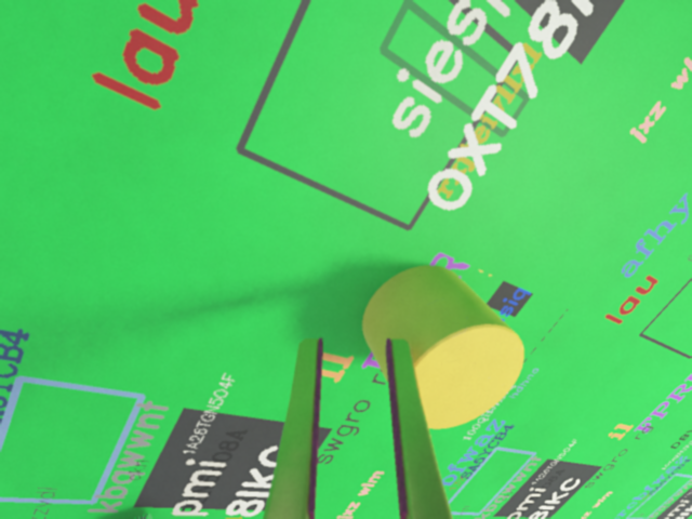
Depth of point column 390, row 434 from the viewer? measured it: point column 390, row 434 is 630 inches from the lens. It looks closer to 7.1 inches, so I'd double-check that 630 inches.
